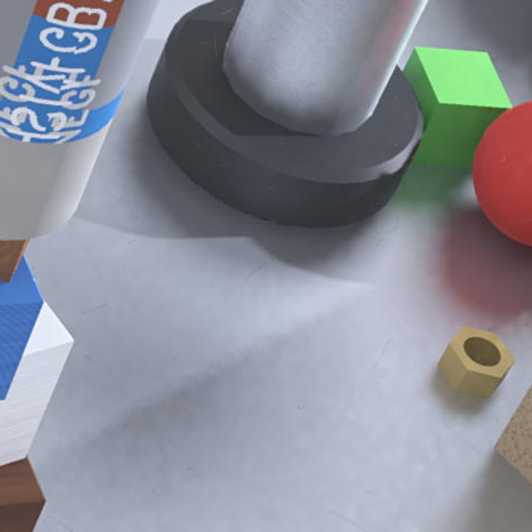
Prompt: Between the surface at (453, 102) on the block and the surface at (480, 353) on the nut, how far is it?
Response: 126 mm

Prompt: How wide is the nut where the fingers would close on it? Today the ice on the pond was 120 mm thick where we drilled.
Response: 26 mm

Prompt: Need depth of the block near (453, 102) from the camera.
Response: 1136 mm

